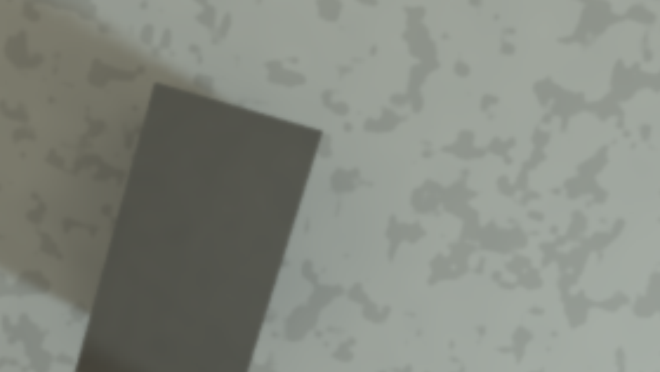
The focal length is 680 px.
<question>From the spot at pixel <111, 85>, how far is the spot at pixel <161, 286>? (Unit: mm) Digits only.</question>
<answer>70</answer>
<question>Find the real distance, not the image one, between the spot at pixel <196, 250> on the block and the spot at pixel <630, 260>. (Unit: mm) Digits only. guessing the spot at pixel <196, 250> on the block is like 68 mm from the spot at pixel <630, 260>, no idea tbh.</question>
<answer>139</answer>
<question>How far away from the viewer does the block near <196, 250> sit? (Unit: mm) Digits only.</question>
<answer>147</answer>
